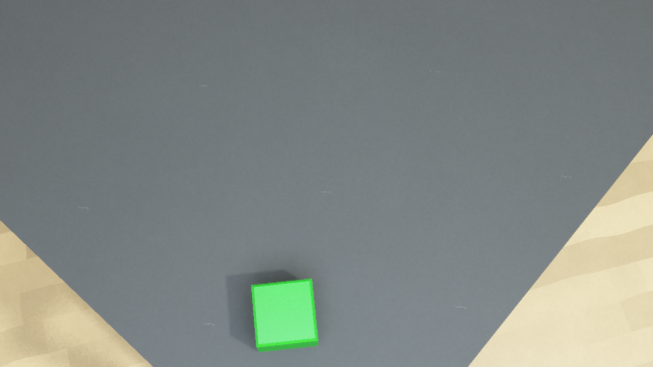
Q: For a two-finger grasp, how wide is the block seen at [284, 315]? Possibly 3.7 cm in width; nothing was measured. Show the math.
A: Depth ≈ 32.8 cm
Endpoints: (254, 318), (313, 312)
Span in the image = √((313 − 254)² + (318 − 312)²) = 59 px
Focal length ≈ 1020 px
Actual span = depth × span in the image ÷ focal length = 32.8 × 59 ÷ 1020 = 1.9 cm
